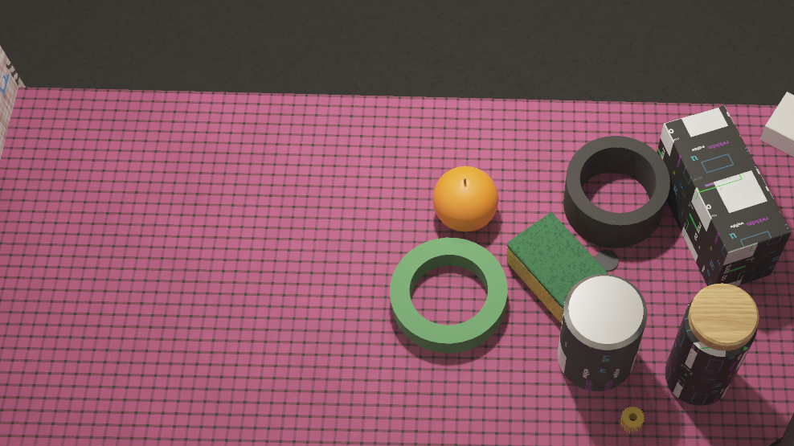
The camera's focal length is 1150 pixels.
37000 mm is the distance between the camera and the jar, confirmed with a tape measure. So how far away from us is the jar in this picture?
That 37000 mm doesn't fit this picture. I'd estimate 964 mm.
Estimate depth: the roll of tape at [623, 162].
Roughly 1181 mm.
